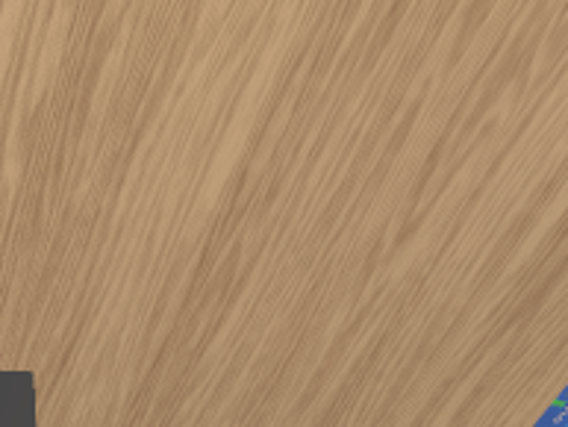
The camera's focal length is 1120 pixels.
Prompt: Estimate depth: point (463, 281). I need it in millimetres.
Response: Around 496 millimetres.

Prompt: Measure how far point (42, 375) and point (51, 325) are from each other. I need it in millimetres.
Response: Around 34 millimetres.

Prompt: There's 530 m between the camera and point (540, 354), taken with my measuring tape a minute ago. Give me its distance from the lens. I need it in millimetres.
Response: That 530 m doesn't fit this picture. I'd estimate 530 millimetres.

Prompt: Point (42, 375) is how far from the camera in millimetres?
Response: Around 515 millimetres.

